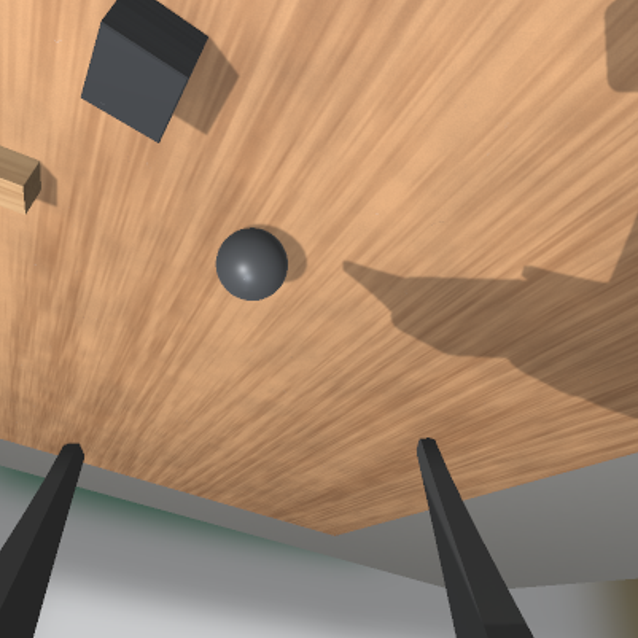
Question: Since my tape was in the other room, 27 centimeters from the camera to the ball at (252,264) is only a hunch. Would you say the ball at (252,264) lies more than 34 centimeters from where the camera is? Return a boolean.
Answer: false

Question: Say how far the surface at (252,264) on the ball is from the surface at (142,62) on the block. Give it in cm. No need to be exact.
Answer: roughly 11 centimeters

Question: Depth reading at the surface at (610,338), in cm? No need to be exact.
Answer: roughly 35 centimeters

